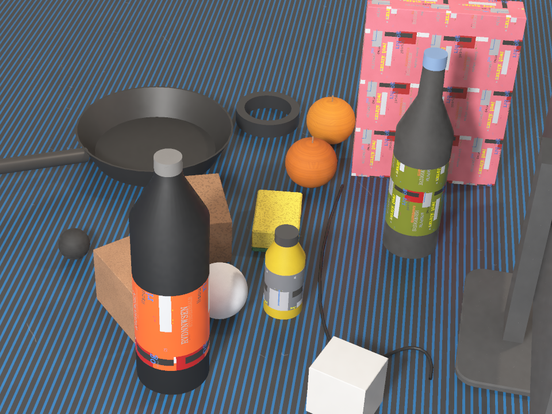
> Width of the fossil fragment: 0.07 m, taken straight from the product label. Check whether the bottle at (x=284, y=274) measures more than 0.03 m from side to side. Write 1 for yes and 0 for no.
1
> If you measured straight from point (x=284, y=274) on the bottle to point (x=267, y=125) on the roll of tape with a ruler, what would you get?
0.43 m
